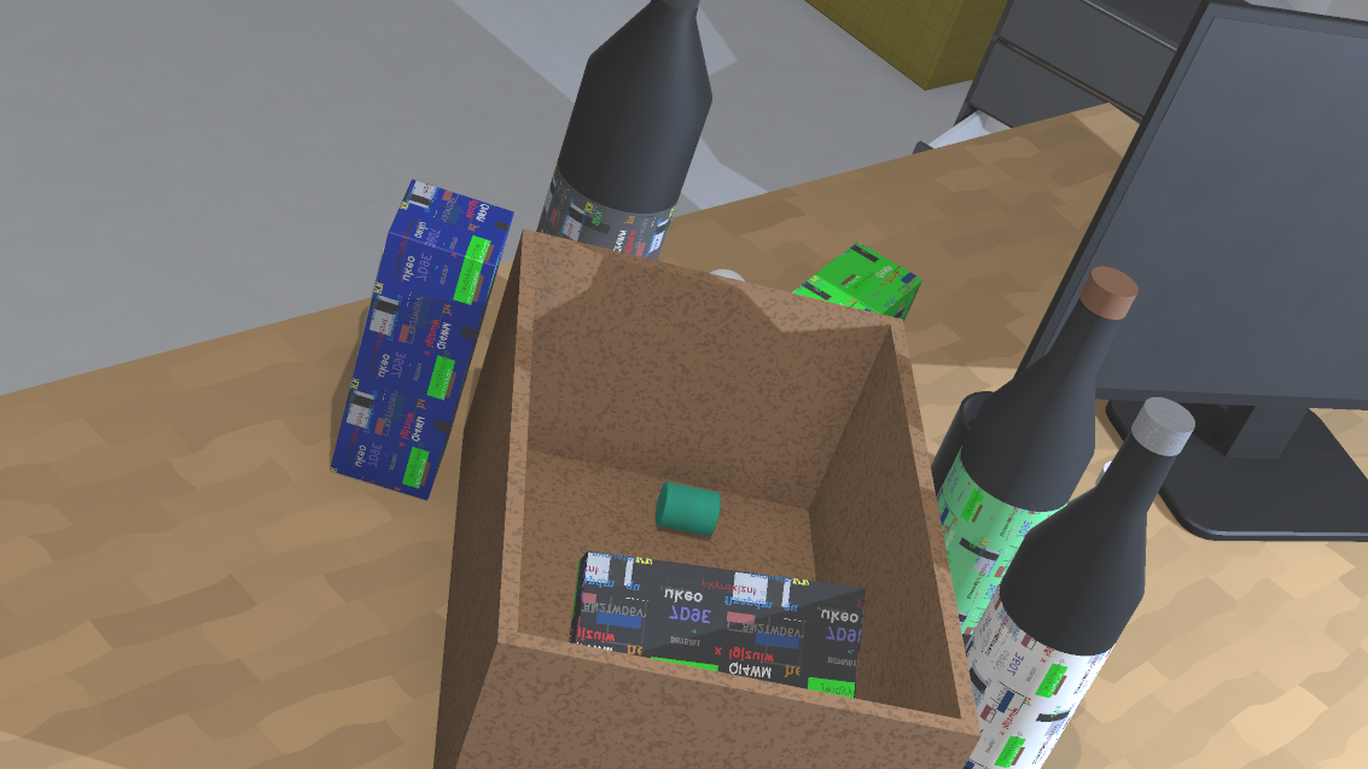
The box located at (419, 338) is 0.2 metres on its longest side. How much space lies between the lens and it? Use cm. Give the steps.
Actual size = 20.0 cm (as stated)
Opposite edges: (375, 484), (459, 194)
Apparent size = sqrt((459 - 375)**2 + (484 - 194)**2) = 302 px
Focal length ~ 2050 px
Distance = focal length * actual size / apparent size = 2050 * 20.0 / 302 = 135.8 cm
